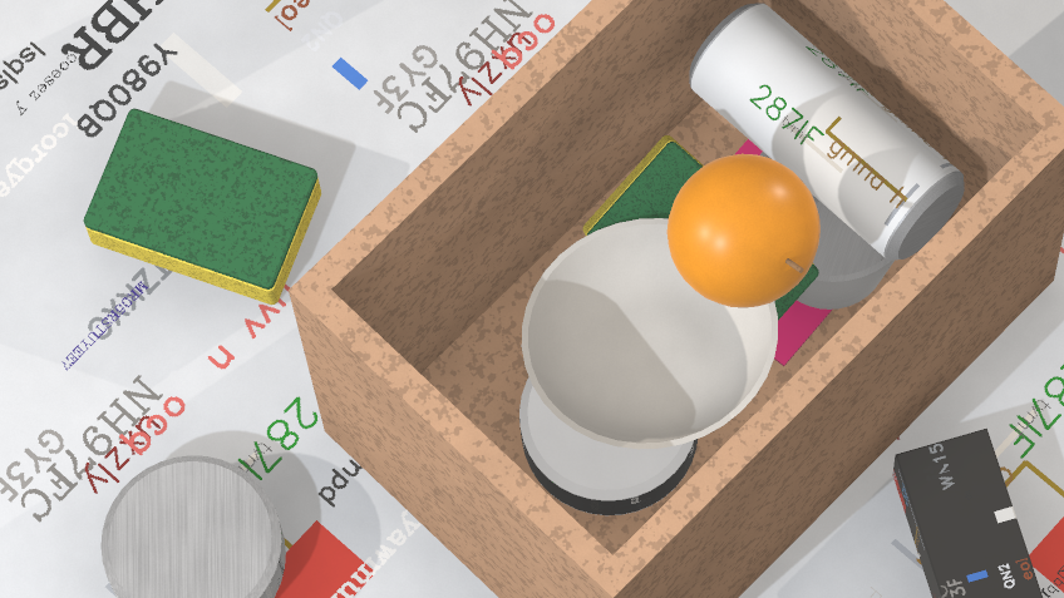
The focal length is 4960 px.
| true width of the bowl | 0.11 m |
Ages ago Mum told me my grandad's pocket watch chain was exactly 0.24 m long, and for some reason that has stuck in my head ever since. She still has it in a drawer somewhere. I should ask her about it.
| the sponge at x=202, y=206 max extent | 0.1 m |
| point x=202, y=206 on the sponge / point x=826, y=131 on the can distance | 0.32 m |
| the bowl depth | 2.27 m |
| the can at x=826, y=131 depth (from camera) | 2.29 m |
